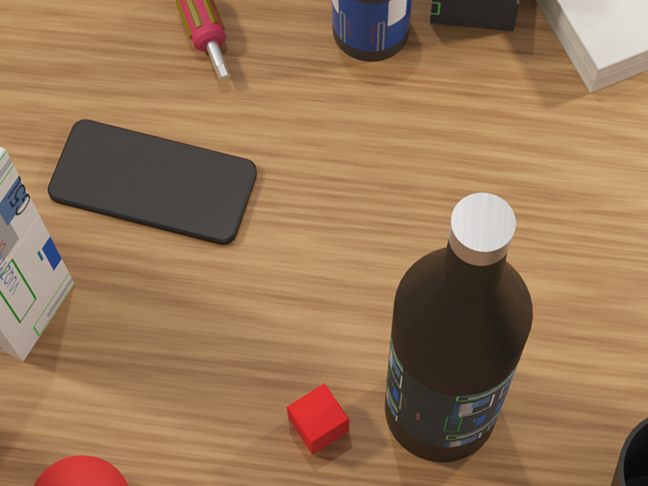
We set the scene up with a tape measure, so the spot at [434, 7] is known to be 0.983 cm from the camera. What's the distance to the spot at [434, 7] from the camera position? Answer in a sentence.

About 0.983 meters, going by the photo. Is 0.983 cm a typo?

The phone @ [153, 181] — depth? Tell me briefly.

Around 0.945 meters.

